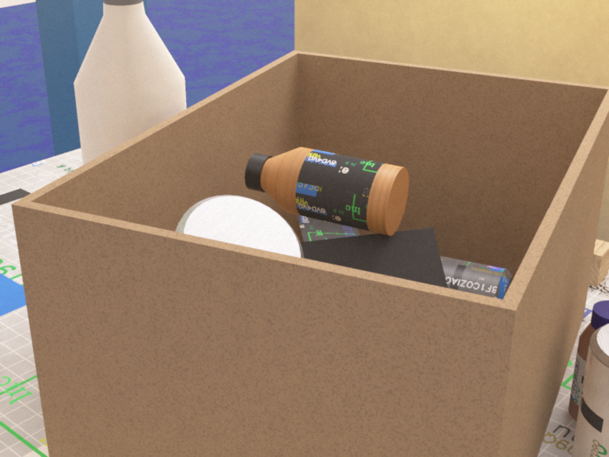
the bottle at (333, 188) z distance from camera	679mm
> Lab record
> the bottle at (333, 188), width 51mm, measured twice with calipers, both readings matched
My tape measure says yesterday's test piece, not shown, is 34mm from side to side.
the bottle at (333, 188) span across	51mm
